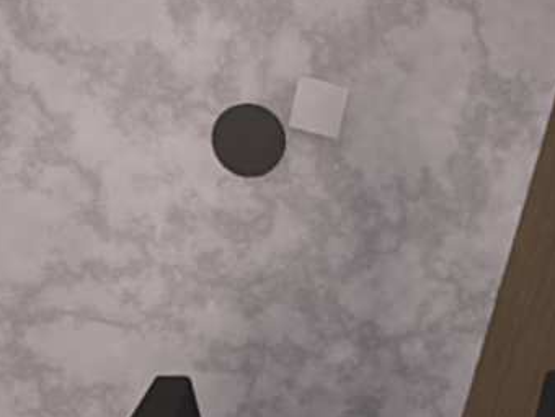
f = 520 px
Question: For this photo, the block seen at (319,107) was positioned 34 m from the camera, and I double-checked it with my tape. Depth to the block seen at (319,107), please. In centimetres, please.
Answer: Roughly 34cm. The 34 m figure must have the wrong number or unit.

